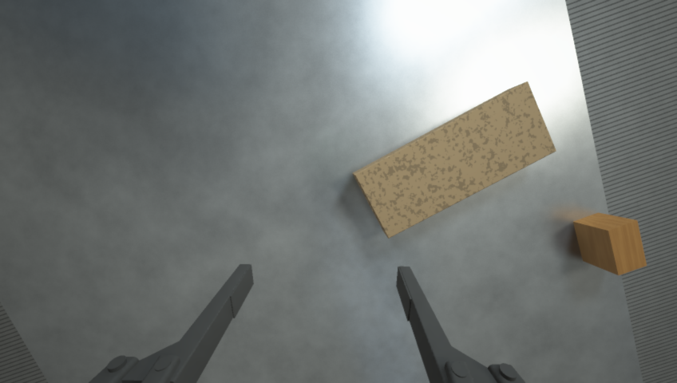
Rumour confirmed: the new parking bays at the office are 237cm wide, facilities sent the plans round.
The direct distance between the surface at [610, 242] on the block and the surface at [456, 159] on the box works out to 18cm.
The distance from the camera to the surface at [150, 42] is 23cm.
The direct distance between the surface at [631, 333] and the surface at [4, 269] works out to 73cm.
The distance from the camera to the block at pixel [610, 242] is 23cm.
